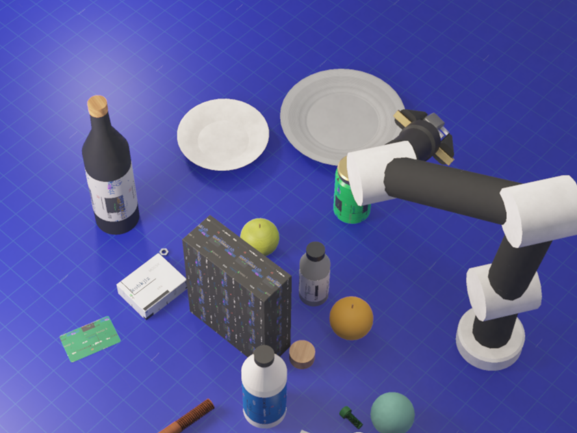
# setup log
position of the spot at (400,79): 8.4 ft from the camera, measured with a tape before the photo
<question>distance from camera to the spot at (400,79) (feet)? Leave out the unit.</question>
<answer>8.4</answer>
